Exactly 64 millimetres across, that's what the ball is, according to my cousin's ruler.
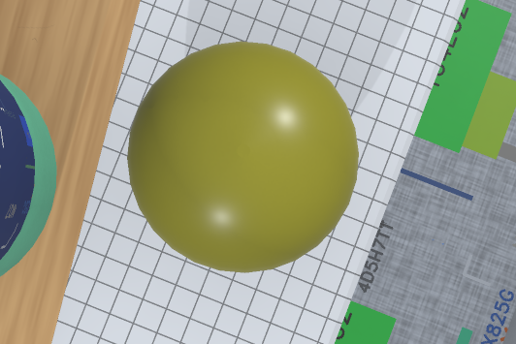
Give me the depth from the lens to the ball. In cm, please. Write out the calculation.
Real span = 6.4 cm (from the question)
Edge pixels: (161, 75), (324, 238)
Span in the image = sqrt((324 - 161)^2 + (238 - 75)^2) = 231 px
Focal length ≈ 1150 px
Depth = focal length * real span / span in the image = 1150 * 6.4 / 231 = 31.9 cm
